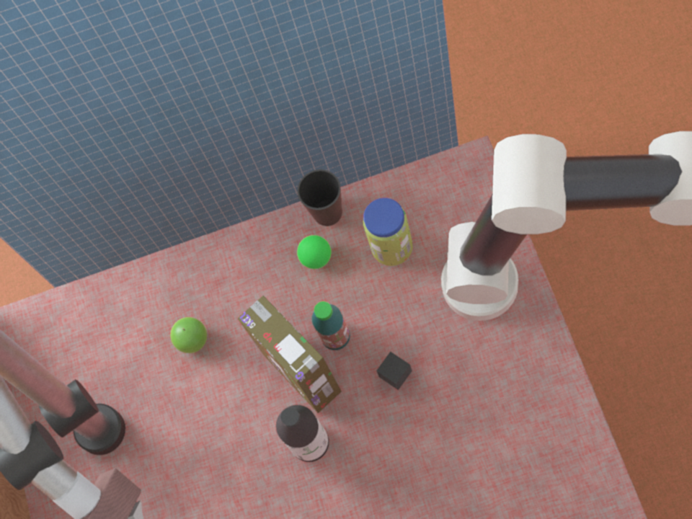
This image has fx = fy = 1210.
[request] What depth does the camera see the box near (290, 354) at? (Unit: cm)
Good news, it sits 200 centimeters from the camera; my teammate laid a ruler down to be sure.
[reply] 200 centimeters
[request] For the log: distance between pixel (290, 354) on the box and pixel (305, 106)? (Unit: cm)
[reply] 76 centimeters
